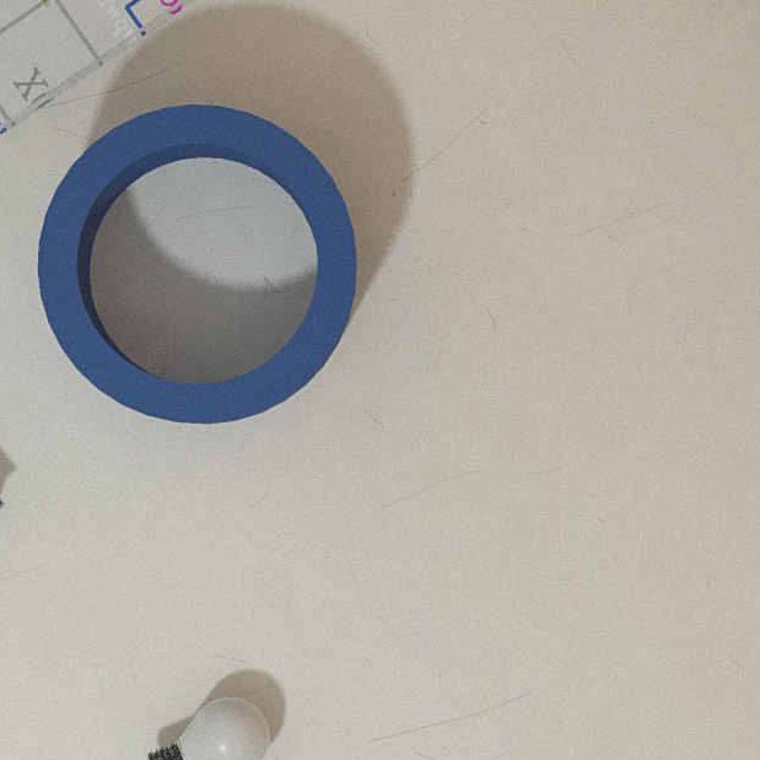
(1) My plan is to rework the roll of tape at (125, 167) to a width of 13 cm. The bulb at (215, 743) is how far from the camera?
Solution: Approximately 96.7 cm.
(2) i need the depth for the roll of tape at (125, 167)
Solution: Roughly 95.8 cm from the viewpoint.
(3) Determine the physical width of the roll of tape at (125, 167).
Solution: 10 cm wide.
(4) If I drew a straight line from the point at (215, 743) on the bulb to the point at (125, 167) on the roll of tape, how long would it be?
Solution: ~18.6 cm
